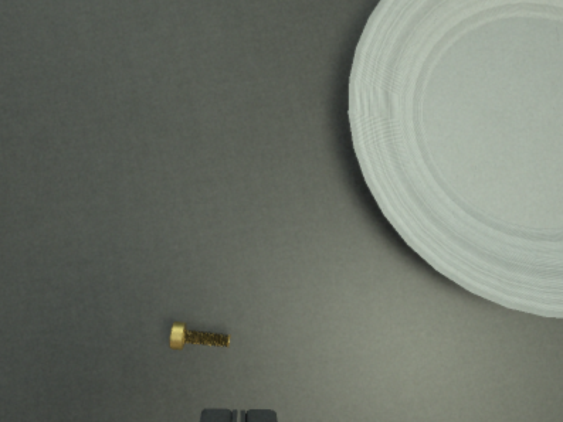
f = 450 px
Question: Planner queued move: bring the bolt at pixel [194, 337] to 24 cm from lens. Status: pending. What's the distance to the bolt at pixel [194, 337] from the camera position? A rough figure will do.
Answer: The bolt at pixel [194, 337] sits 25 cm from the camera.

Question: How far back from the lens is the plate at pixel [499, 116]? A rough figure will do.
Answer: The depth of the plate at pixel [499, 116] is 29 cm.

